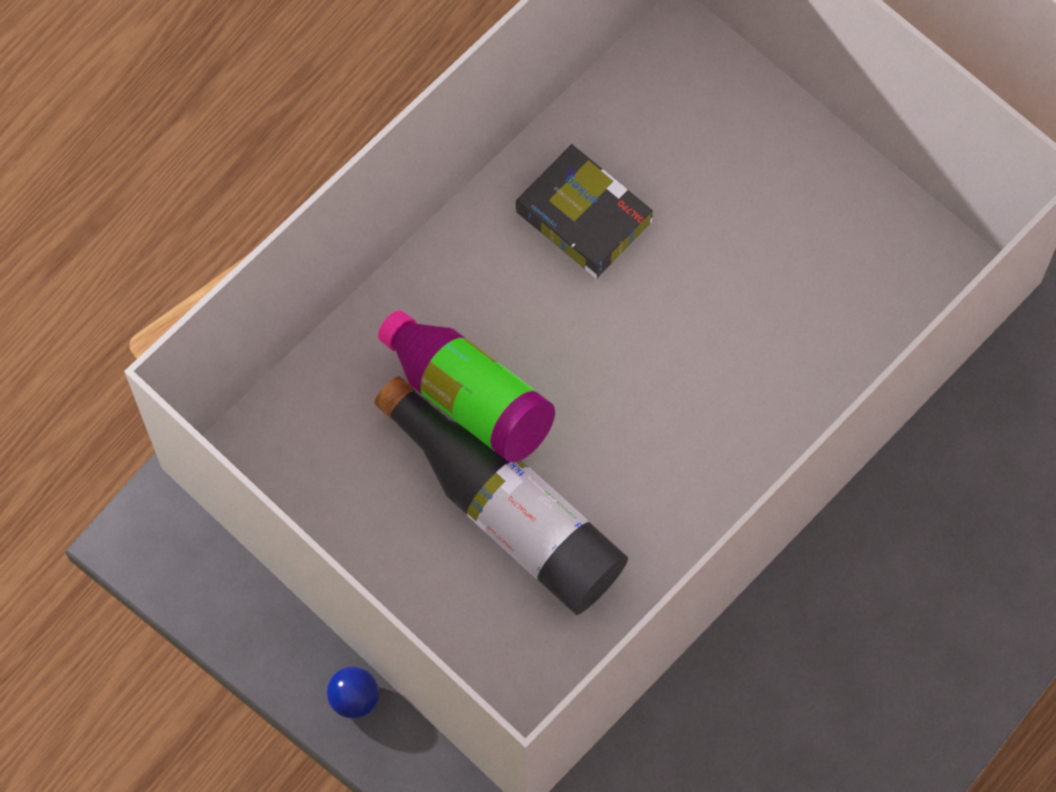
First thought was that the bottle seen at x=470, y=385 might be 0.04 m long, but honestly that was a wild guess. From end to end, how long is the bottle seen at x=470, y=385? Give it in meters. Approximately 0.16 m
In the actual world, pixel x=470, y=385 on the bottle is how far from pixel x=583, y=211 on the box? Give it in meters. Approximately 0.21 m
